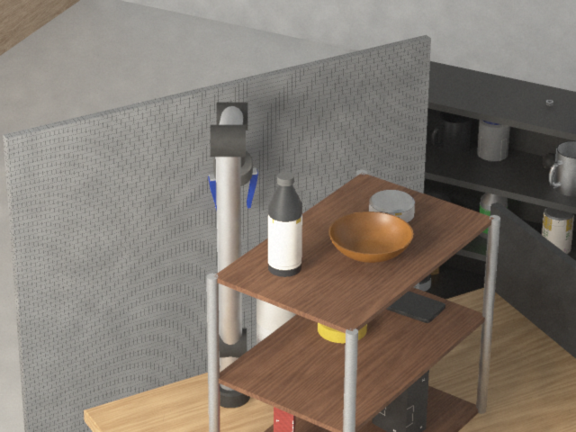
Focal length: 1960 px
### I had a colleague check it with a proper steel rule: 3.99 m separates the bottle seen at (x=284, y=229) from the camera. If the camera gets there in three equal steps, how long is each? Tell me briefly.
That would be 1.33 m.

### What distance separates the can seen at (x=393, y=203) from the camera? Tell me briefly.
4.23 m.

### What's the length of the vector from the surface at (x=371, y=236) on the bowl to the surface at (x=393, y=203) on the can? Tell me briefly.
Straight line: 0.1 m.

